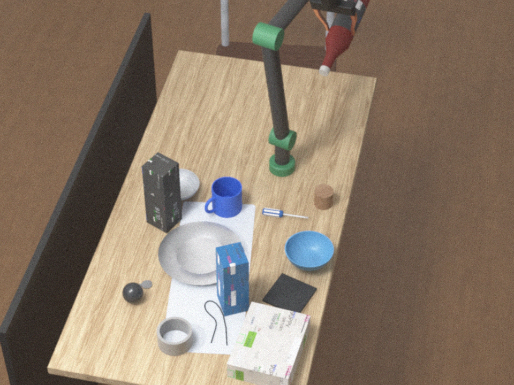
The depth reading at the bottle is 3.72m.
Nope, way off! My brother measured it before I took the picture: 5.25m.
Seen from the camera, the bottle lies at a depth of 5.25m.
